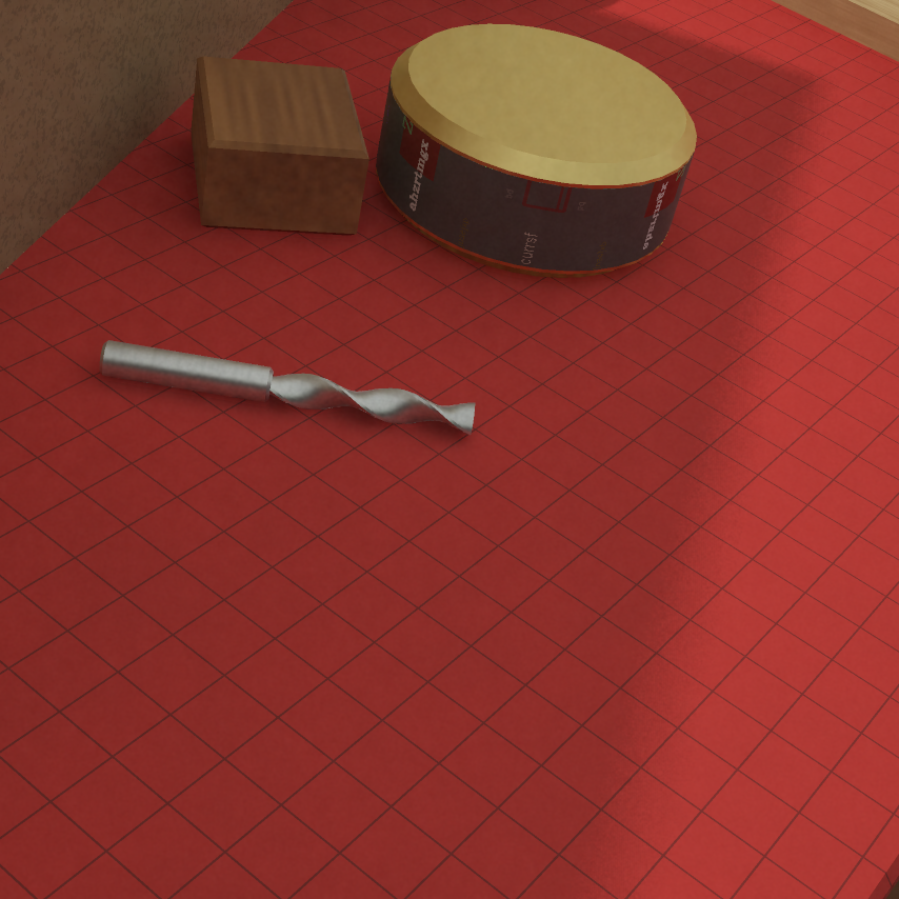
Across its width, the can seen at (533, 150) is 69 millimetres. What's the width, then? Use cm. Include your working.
Physical span = 6.9 cm (your figure)
There's nothing to calculate: the width is 6.9 cm.
